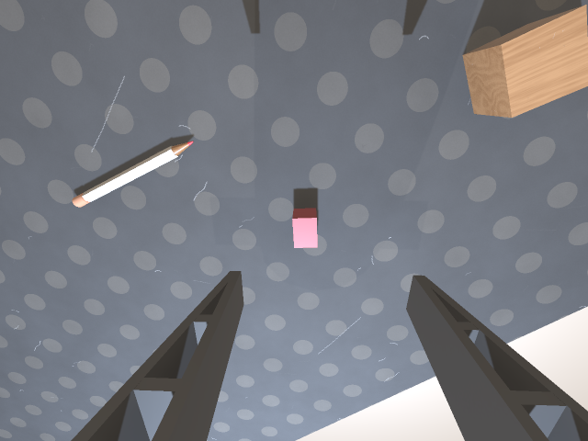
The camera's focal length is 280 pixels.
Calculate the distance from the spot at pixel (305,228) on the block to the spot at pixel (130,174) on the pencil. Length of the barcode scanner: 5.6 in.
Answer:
5.4 in
